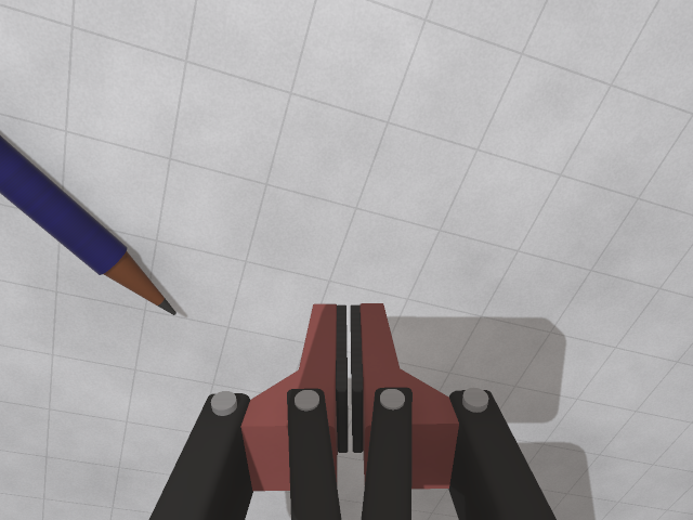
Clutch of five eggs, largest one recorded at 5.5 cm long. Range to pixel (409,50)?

It's 15.6 cm away.

